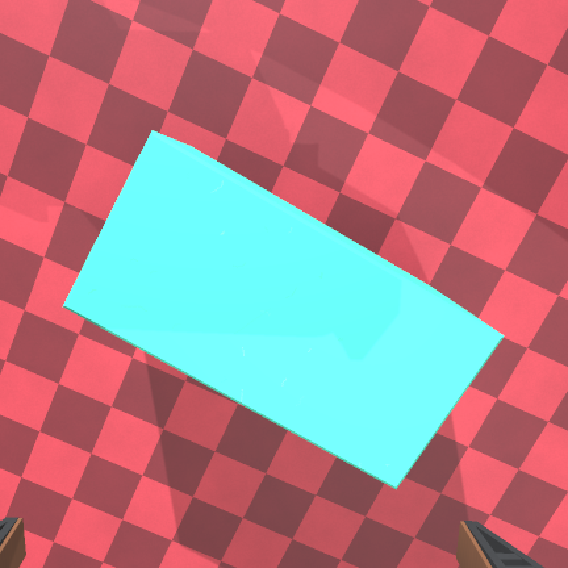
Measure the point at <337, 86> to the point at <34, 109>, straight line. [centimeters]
Around 13.4 centimeters.
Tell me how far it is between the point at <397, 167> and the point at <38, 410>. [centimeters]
Around 20.8 centimeters.
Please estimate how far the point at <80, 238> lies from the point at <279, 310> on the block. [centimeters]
Around 12.5 centimeters.
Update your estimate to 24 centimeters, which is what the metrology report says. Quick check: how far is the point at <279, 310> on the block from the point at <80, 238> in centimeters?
24 centimeters.
